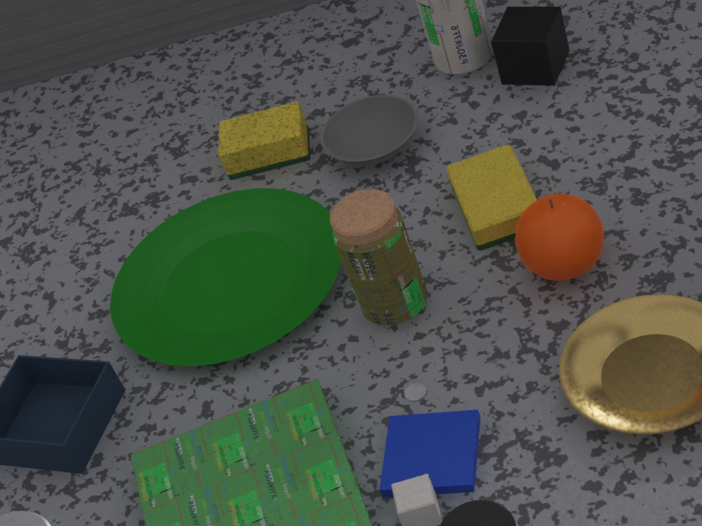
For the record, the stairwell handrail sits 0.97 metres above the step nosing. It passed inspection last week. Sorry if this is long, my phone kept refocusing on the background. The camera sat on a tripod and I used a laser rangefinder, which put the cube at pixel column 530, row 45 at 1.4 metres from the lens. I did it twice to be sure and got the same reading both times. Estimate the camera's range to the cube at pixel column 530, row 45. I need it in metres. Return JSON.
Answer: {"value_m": 1.4}
